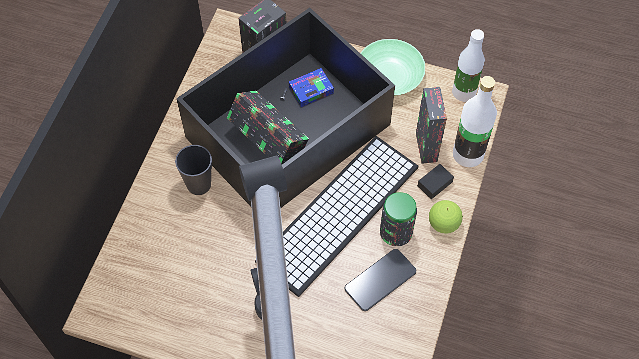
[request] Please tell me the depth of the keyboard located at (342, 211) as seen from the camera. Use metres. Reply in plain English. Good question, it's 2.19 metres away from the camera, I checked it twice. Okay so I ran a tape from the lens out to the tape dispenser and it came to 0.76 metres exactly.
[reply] No need to estimate: it's 2.19 metres.
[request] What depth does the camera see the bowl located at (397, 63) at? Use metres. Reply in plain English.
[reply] It's 2.41 metres away.
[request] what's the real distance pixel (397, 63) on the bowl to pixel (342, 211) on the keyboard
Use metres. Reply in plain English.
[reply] I get 0.45 metres.
